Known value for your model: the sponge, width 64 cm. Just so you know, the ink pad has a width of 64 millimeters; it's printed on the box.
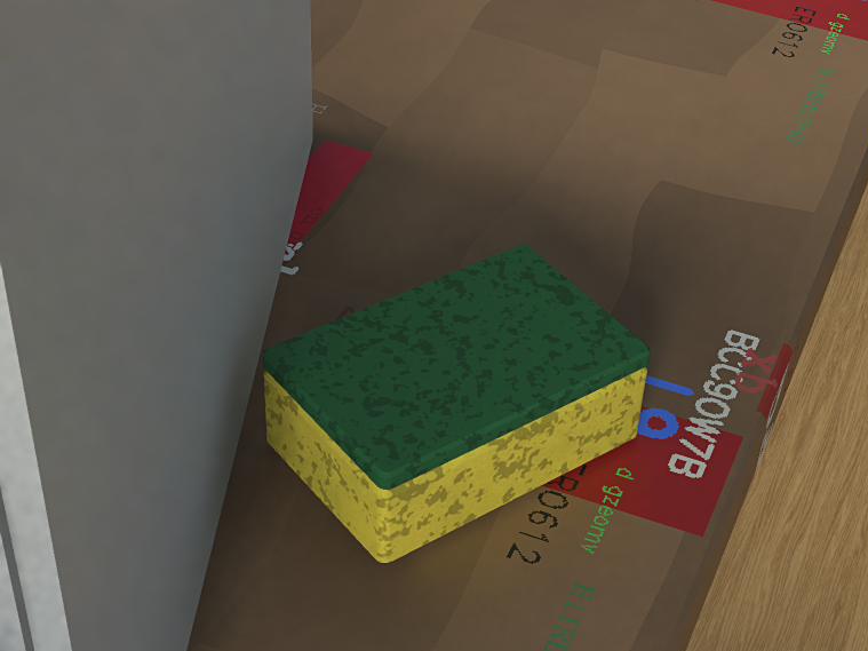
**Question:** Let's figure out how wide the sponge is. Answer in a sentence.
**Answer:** 64 cm can't be right. It looks like about 64 millimeters.

